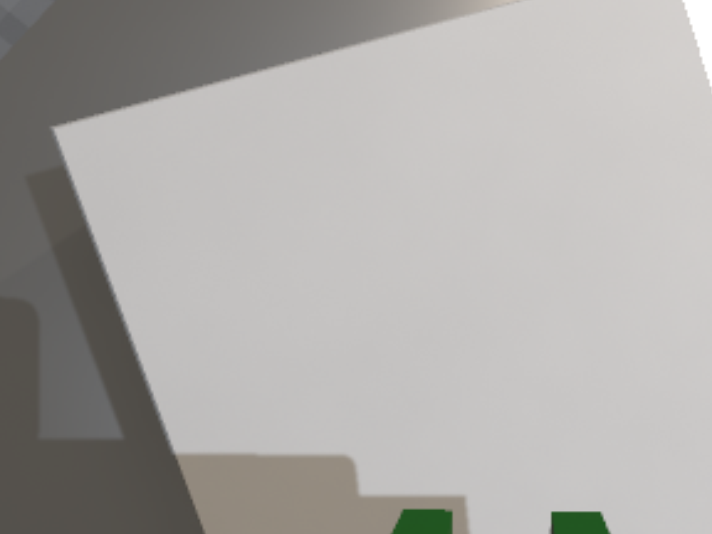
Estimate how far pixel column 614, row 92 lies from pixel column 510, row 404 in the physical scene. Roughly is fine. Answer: About 8 centimeters
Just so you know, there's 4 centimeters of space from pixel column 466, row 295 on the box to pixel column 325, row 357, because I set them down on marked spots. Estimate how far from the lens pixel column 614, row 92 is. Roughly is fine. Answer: About 24 centimeters
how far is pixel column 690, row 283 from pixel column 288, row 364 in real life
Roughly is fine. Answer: About 11 centimeters
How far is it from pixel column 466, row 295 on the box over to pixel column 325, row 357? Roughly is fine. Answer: 4 centimeters
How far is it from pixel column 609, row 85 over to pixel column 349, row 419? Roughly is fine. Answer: About 11 centimeters
